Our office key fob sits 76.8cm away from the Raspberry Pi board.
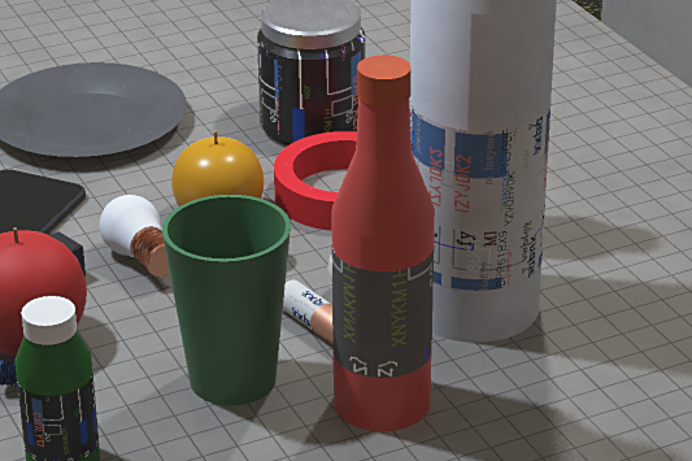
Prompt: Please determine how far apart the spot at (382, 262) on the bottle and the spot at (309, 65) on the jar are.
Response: About 35.3cm.

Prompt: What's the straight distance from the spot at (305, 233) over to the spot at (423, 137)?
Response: About 19.9cm.

